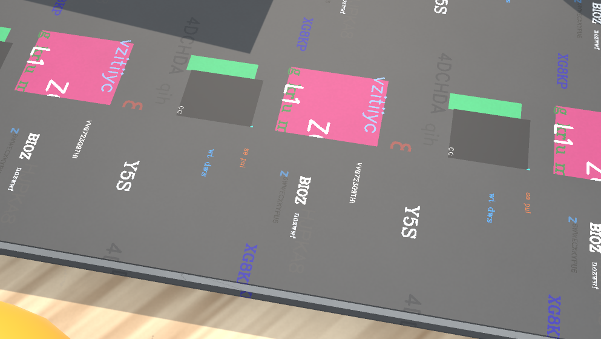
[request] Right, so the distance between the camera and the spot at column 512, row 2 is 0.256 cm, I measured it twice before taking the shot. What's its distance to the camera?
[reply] It looks closer to 0.256 m, so I'd double-check that 0.256 cm.
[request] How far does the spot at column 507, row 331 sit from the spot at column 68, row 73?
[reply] 0.15 m
